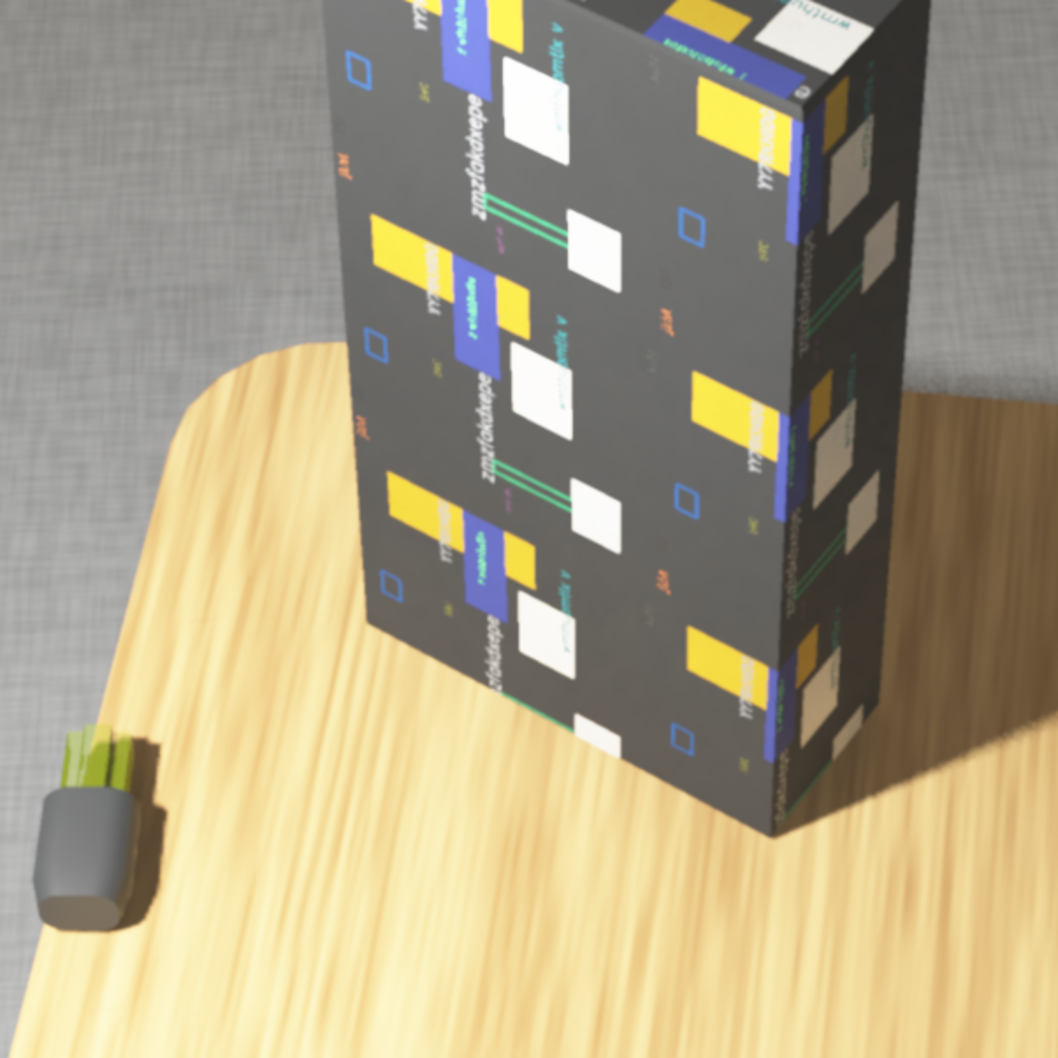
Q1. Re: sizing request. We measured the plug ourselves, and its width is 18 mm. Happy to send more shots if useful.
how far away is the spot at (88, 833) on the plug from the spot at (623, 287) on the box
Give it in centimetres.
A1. 15.6 centimetres.

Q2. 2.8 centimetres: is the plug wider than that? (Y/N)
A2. N.

